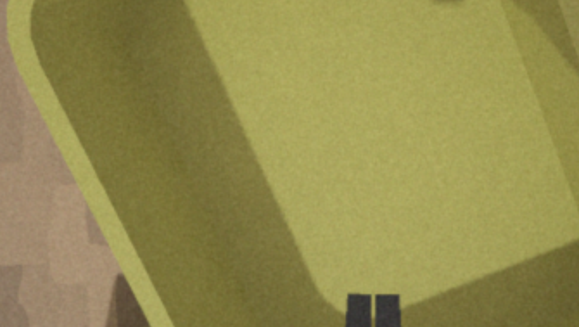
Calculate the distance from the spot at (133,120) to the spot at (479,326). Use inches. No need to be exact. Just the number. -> 6
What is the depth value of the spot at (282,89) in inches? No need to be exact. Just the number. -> 9
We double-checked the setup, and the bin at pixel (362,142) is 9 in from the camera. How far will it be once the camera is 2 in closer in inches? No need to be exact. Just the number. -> 7
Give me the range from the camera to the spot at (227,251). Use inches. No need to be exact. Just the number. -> 10
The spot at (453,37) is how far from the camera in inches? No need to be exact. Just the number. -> 8
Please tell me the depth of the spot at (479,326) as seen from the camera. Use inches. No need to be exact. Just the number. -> 9
